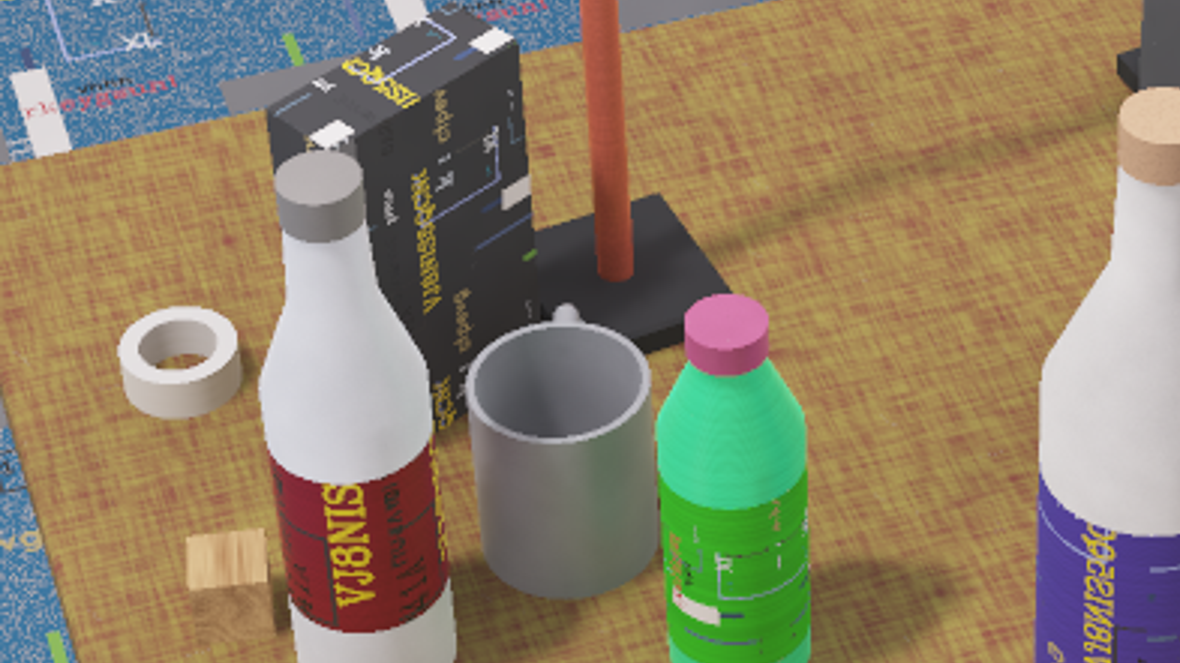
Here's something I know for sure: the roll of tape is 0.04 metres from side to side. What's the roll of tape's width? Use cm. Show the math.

Physical span ~ 4.0 cm (as stated)
So the width is 4.0 cm.
